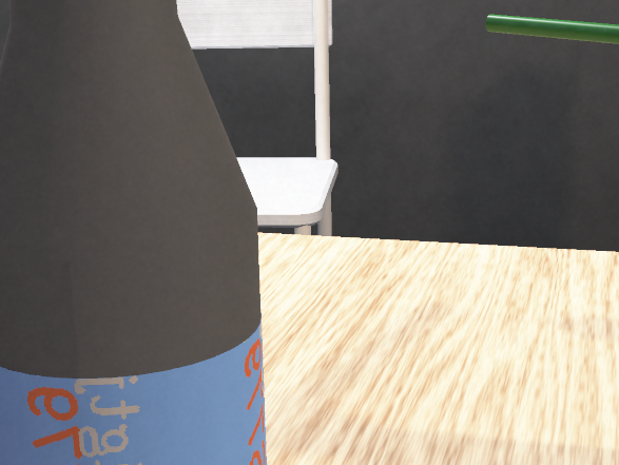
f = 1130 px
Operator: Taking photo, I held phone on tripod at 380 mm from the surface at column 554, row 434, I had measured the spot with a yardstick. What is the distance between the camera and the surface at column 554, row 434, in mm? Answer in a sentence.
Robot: That's 380 mm.
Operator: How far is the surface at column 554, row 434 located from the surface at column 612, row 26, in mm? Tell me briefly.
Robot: 134 mm
